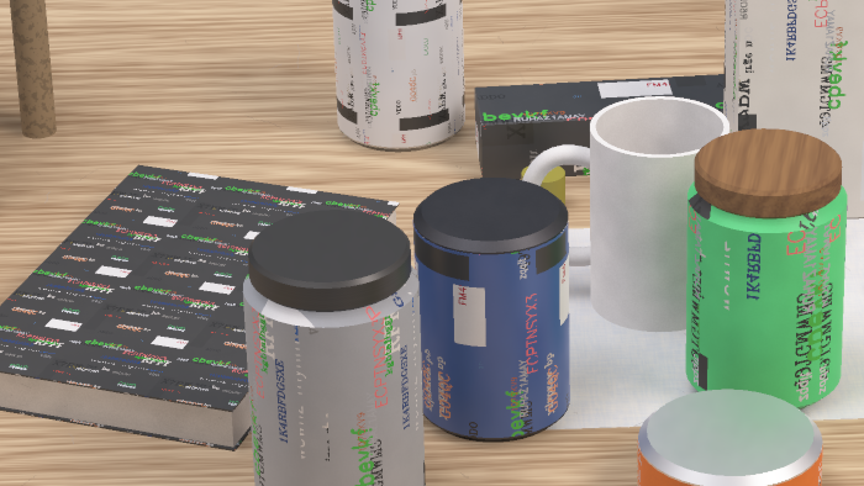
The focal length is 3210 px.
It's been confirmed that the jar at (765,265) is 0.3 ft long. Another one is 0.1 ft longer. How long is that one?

0.4 ft.

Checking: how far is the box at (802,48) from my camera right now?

Roughly 4 ft.

